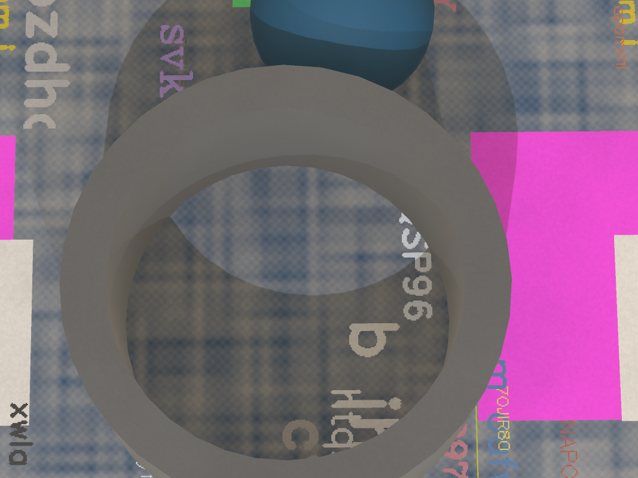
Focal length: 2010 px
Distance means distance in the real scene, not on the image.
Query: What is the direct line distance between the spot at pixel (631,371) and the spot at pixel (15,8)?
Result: Approximately 17.2 cm.
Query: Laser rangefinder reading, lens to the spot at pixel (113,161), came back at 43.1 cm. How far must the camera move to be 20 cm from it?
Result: 23.1 cm.
